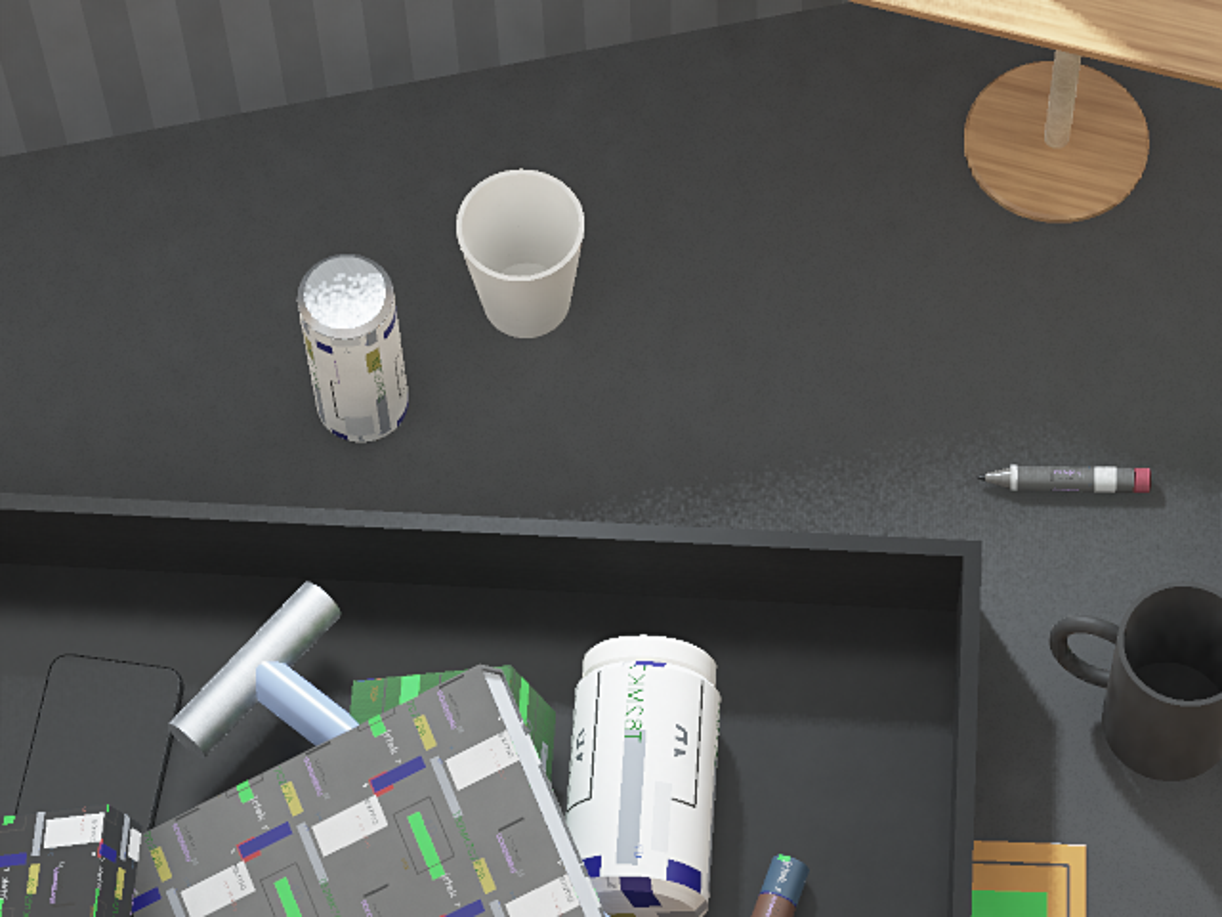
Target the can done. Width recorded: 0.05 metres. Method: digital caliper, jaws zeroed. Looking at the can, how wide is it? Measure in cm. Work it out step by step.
Actual span = 5.0 cm (from the question)
There's nothing to calculate: the width is 5.0 cm.
